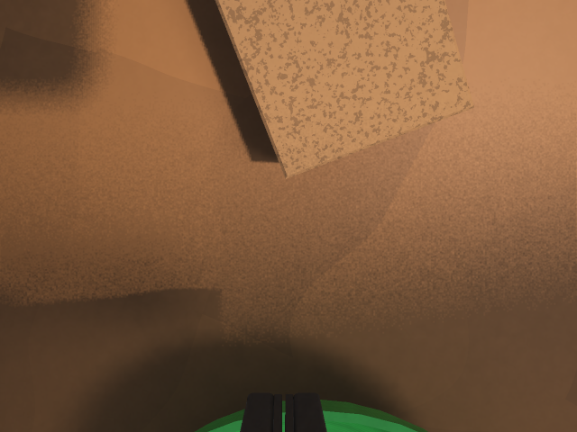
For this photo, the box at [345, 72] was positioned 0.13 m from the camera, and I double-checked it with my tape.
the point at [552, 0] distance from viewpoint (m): 0.15
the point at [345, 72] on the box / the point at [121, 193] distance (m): 0.08
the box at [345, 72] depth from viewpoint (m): 0.13
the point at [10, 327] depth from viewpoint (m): 0.18
